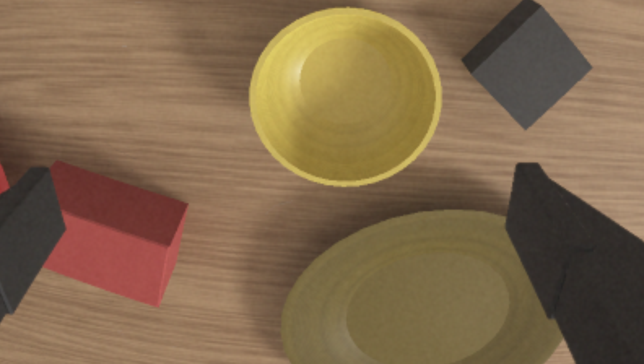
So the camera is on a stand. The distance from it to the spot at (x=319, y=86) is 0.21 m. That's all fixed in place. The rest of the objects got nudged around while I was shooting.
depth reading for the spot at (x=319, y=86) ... 0.21 m.
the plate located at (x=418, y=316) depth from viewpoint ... 0.272 m.
